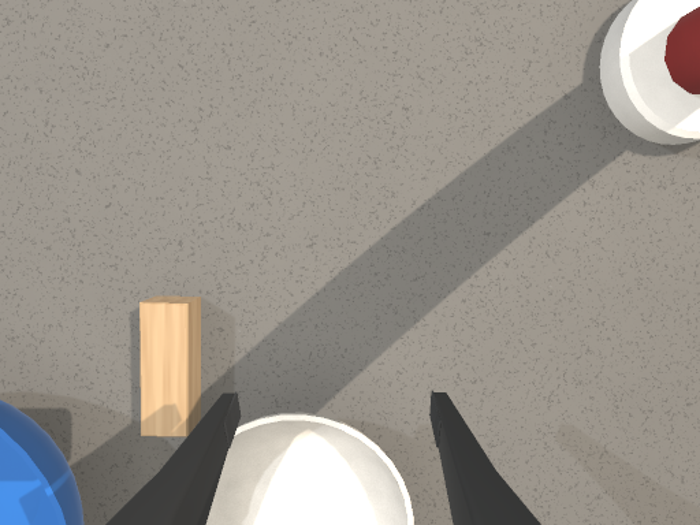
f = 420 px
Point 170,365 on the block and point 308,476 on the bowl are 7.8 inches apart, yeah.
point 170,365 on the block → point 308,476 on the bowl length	7.8 inches.
